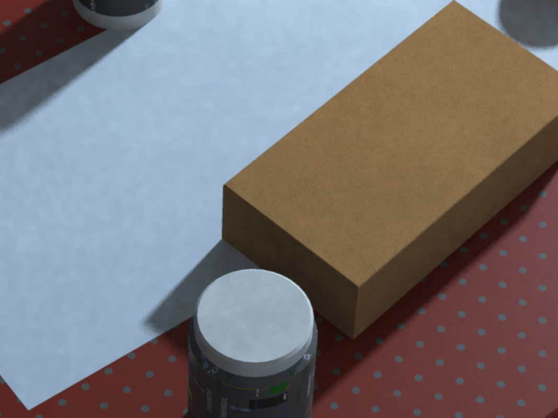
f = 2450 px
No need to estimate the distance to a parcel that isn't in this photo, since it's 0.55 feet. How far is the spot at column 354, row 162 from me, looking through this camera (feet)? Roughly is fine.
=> The camera is 5 feet from the spot at column 354, row 162.
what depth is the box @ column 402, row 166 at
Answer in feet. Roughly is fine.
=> Close to 5 feet.
